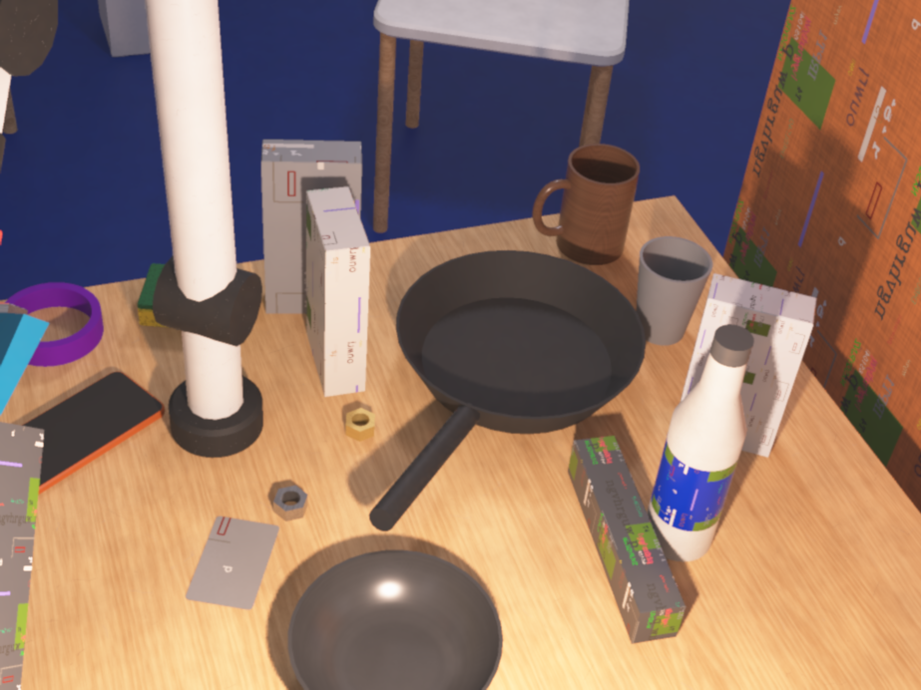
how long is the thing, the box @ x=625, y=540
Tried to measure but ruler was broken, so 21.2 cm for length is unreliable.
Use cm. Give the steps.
Distance ≈ 107.4 cm
Opposite edges: (589, 439), (663, 638)
Span in the image = sqrt((663 - 589)^2 + (638 - 439)^2) = 212 px
Focal length ≈ 1290 px
Real span = distance * span in the image / focal length = 107.4 * 212 / 1290 = 17.7 cm
